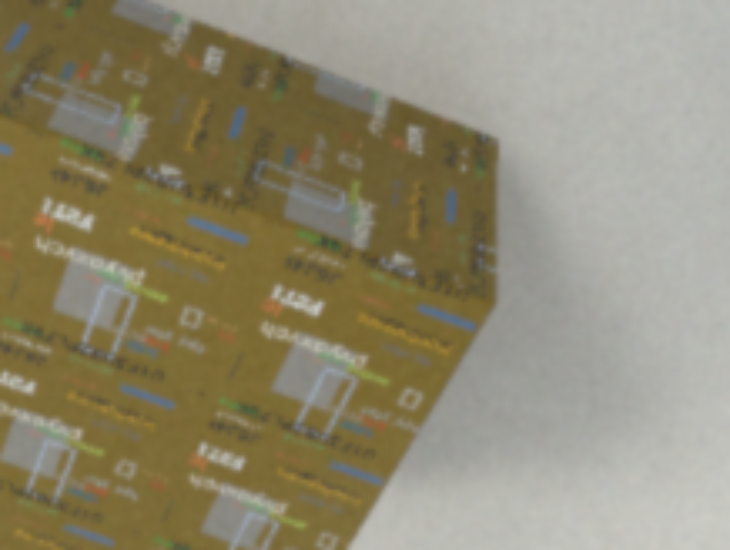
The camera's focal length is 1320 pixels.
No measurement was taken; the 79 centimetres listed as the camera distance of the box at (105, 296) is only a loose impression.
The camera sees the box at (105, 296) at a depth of 37.6 centimetres.
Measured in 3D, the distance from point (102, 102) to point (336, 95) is 8.2 centimetres.
